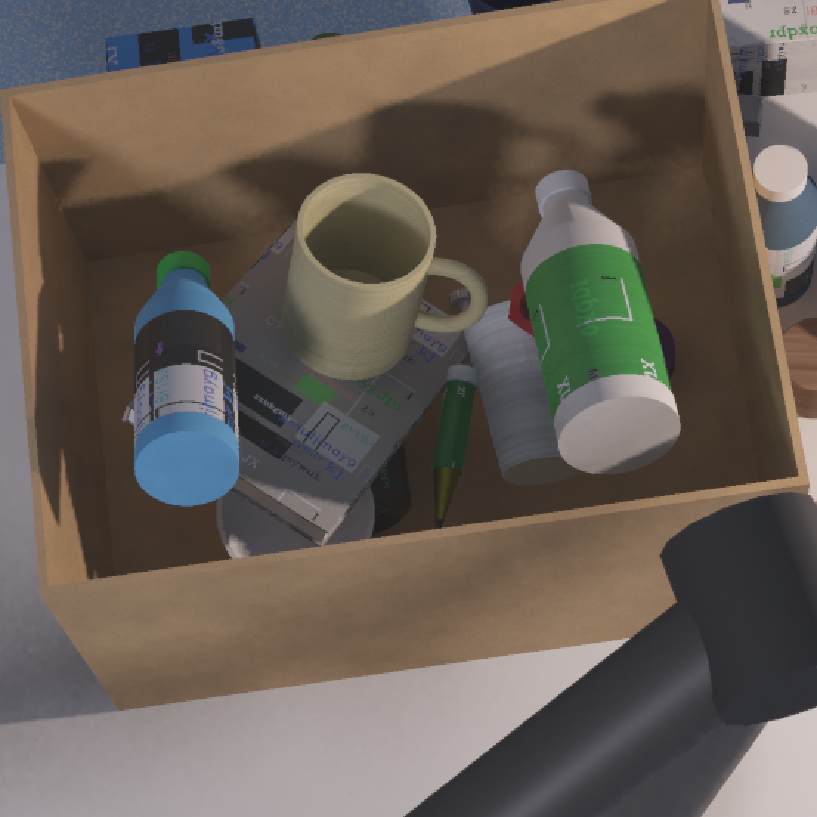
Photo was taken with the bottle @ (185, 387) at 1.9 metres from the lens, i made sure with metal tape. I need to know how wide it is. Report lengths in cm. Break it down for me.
Depth = 190.0 cm, as given
Edges: (135, 378), (235, 378)
Apparent size = 235 - 135 = 100 px
Focal length ≈ 2720 px
Physical size = depth * apparent size / focal length = 190.0 * 100 / 2720 = 7.0 cm
